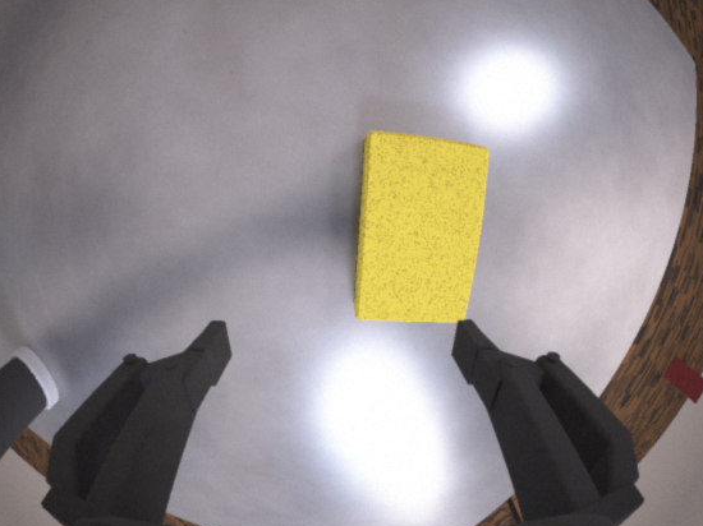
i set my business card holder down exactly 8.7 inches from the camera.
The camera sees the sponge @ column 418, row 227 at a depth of 6.3 inches.
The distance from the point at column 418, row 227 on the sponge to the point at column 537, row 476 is 5.3 inches.
